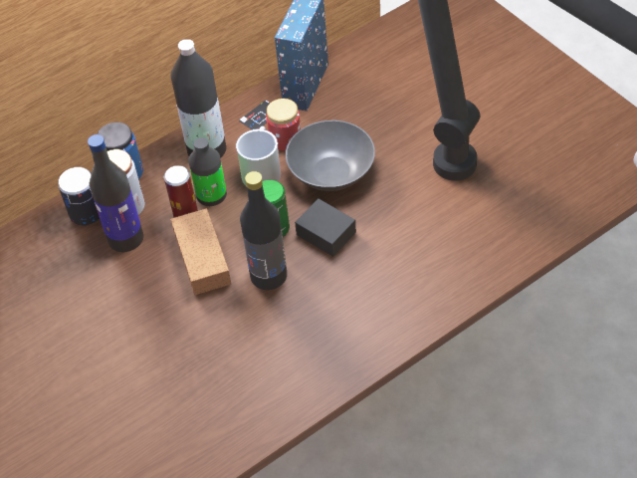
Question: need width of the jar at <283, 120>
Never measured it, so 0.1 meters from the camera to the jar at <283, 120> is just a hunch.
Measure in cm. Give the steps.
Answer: Depth: about 249.7 cm
Opposite edges: (268, 126), (300, 122)
Size in the image = sqrt((300 - 268)^2 + (126 - 122)^2) = 32 px
Focal length: about 1160 px
Physical size = depth * size in the image / focal length = 249.7 * 32 / 1160 = 6.9 cm
